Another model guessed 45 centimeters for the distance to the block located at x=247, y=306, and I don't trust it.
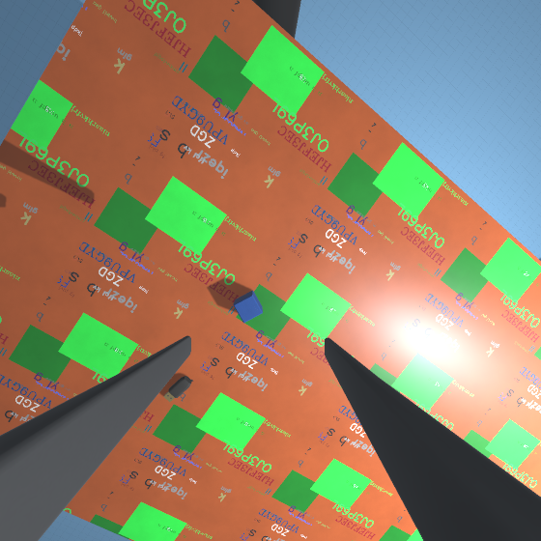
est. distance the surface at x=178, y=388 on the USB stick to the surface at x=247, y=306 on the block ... 15.6 centimeters
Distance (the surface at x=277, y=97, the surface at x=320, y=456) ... 51.9 centimeters
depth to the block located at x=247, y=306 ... 23.5 centimeters
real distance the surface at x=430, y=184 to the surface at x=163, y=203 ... 35.9 centimeters
